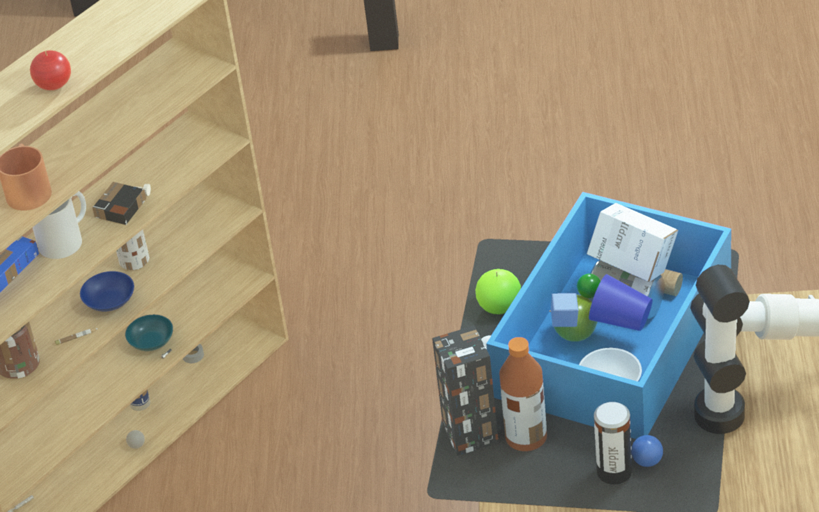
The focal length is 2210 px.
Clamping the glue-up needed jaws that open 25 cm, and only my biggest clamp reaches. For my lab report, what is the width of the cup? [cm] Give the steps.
Distance from the camera ≈ 346.5 cm
Endpoints: (594, 296), (648, 314)
Size in the image = √((648 − 594)² + (314 − 296)²) = 57 px
True size = distance from the camera × size in the image / focal length = 346.5 × 57 / 2210 = 8.9 cm
